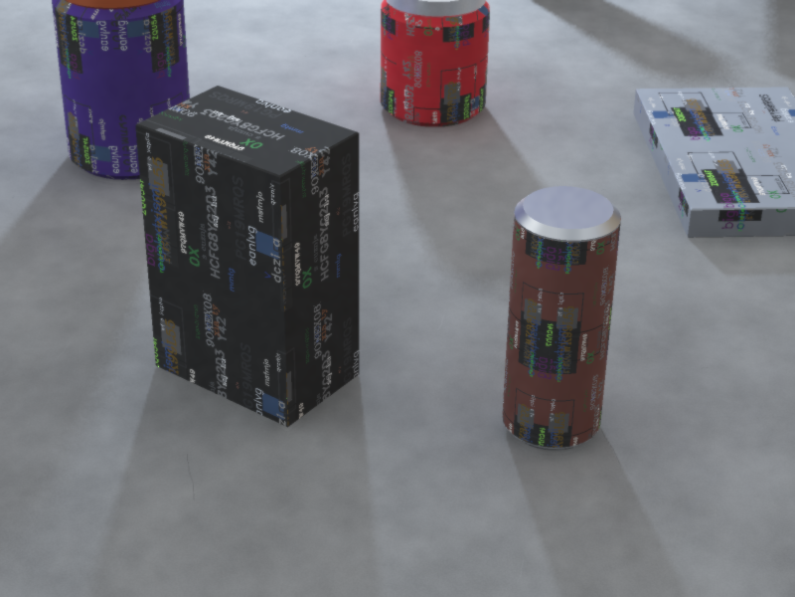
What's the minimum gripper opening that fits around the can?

52 millimeters

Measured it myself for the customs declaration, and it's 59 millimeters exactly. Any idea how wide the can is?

59 millimeters

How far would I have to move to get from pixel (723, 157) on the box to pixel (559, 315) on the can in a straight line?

398 millimeters

